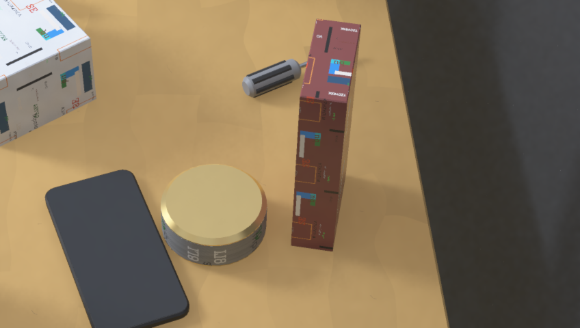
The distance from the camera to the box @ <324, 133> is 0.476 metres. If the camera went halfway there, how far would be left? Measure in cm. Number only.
23.8
